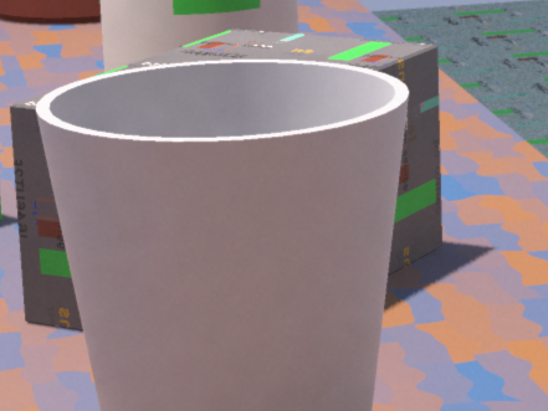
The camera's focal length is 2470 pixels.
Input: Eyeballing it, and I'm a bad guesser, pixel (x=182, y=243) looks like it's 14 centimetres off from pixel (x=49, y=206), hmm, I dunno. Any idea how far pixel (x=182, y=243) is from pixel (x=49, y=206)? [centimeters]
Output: 17
